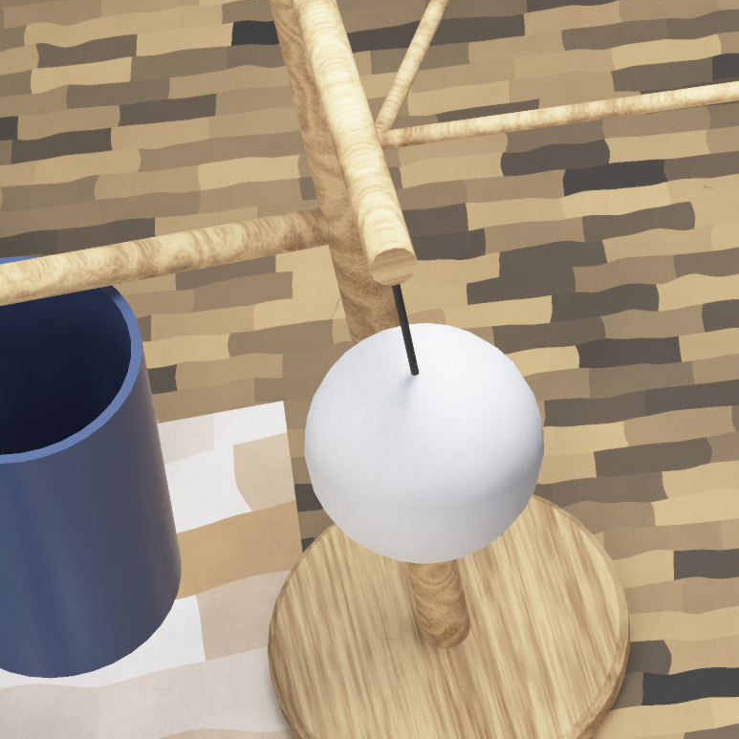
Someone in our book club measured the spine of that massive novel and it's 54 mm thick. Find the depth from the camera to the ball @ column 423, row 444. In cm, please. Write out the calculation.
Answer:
Real span ≈ 5.6 cm
Edges: (340, 527), (508, 359)
Span in pixels = √((508 − 340)² + (527 − 359)²) = 238 px
Focal length ≈ 3360 px
Depth = focal length × real span ÷ span in pixels = 3360 × 5.6 ÷ 238 = 79.1 cm
